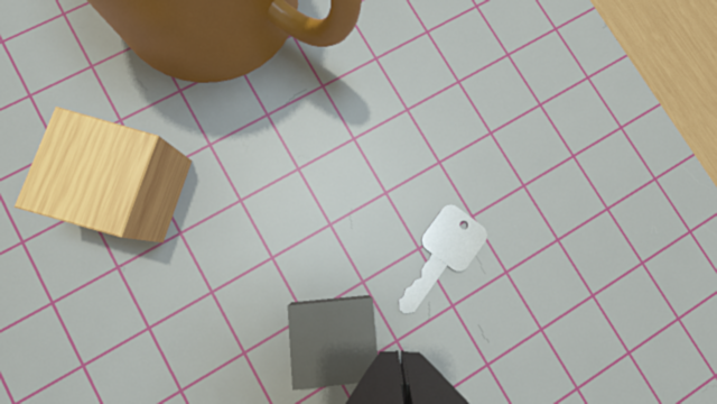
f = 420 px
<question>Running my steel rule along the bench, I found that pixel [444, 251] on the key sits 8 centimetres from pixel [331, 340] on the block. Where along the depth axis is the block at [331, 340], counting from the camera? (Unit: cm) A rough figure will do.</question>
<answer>21 centimetres.</answer>
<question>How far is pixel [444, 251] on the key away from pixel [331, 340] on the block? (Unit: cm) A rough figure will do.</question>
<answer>8 centimetres.</answer>
